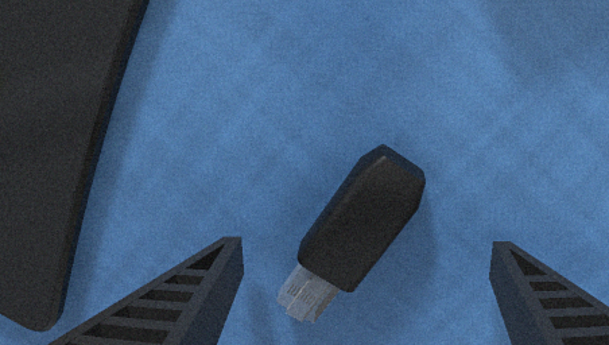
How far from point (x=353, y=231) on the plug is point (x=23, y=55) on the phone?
~10 cm
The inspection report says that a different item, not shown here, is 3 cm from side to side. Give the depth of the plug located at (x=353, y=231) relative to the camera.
~13 cm
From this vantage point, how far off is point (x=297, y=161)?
~14 cm
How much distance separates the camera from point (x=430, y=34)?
~13 cm
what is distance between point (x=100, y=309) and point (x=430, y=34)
~13 cm
